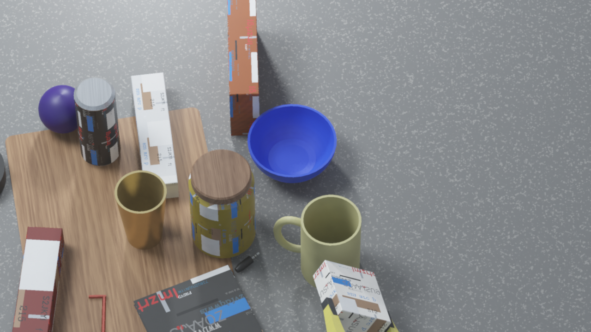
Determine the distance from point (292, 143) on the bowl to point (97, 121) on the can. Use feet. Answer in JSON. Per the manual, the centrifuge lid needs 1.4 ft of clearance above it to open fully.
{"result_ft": 0.9}
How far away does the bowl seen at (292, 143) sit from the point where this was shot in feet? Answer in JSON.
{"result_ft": 10.9}
